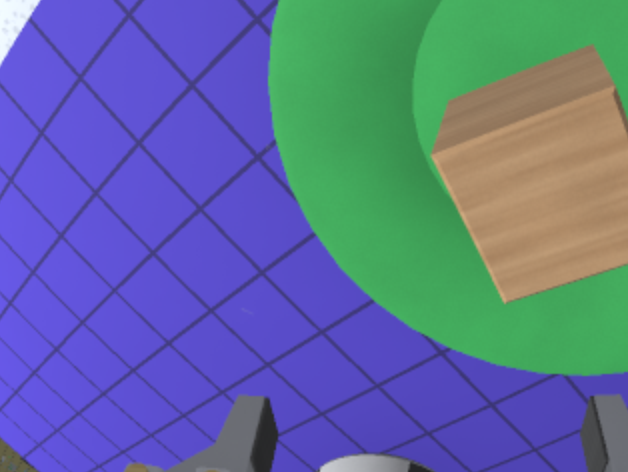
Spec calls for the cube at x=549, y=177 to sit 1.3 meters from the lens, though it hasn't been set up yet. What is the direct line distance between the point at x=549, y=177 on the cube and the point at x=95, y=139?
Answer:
0.161 meters
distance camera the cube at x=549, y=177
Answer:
0.13 meters
